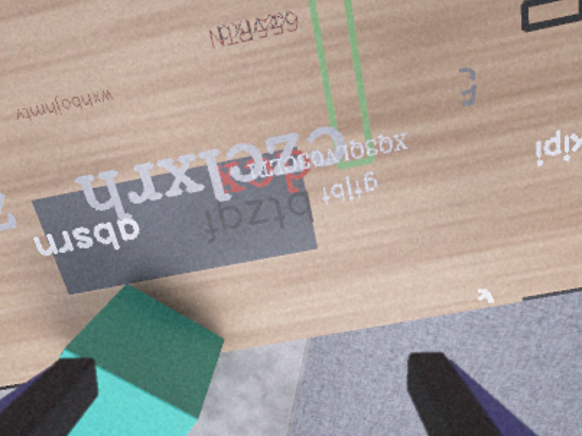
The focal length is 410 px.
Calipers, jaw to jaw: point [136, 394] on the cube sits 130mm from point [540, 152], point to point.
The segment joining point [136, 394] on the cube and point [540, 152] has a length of 130mm.
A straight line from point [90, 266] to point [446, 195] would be 115mm long.
